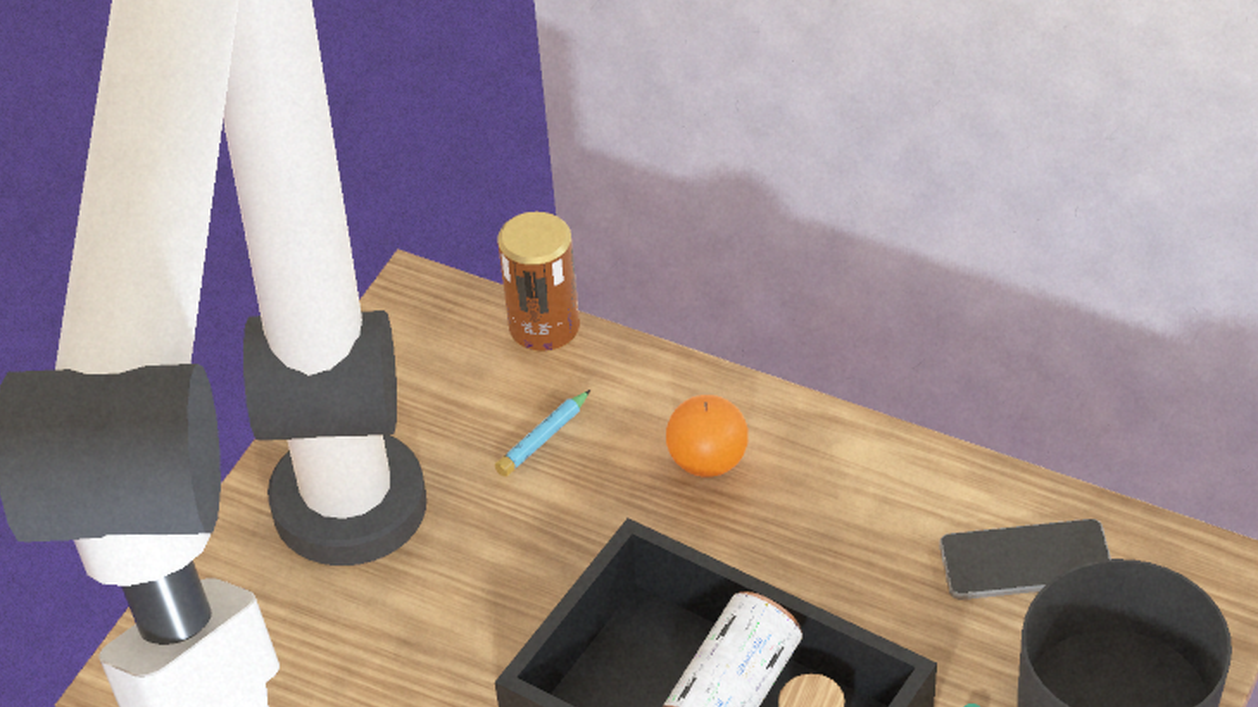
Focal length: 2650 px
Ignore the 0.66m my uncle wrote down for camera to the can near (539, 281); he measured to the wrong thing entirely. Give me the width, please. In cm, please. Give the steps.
Distance from the camera ≈ 239.4 cm
Edges: (504, 285), (573, 278)
Size in the image = √((573 - 504)² + (285 - 278)²) = 69 px
True size = distance from the camera · size in the image / focal length = 239.4 · 69 / 2650 = 6.2 cm
